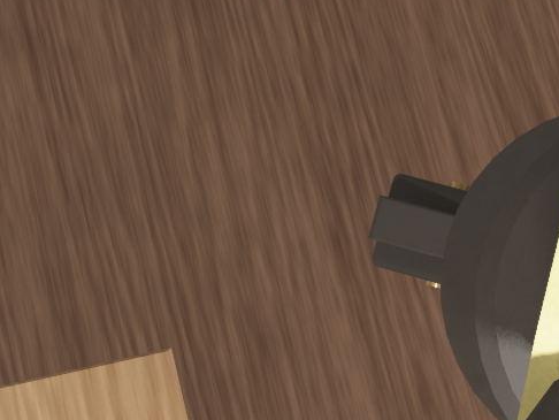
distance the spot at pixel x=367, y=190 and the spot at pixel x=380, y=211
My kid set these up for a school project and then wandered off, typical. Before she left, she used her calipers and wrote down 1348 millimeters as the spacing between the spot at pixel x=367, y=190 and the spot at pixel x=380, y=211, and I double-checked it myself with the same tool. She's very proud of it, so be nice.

1348 millimeters.

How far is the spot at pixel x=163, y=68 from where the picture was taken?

1924 millimeters.

